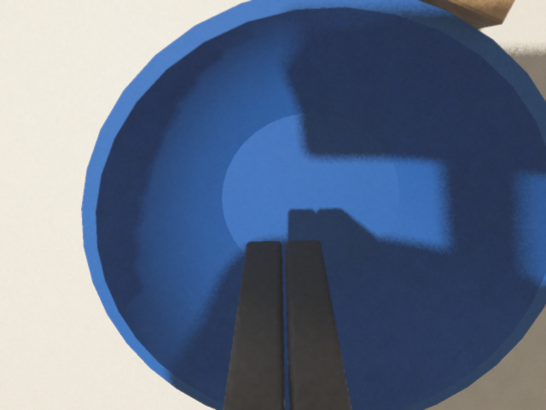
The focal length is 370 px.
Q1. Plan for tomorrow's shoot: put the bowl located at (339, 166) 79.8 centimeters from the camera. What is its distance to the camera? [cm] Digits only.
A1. 10.6

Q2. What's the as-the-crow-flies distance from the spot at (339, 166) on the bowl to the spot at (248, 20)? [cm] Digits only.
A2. 5.4

